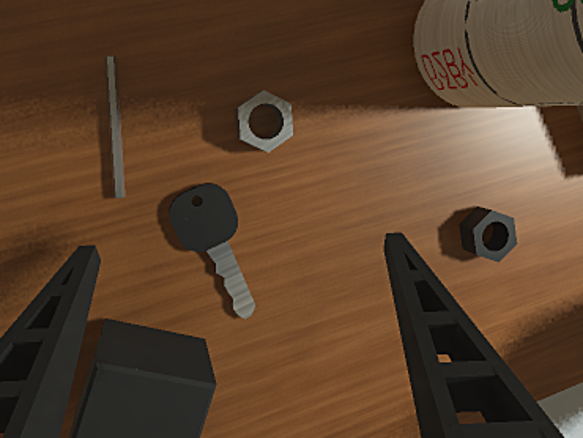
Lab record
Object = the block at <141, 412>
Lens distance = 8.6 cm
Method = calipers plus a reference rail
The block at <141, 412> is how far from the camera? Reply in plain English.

I'll go with the given 8.6 cm.

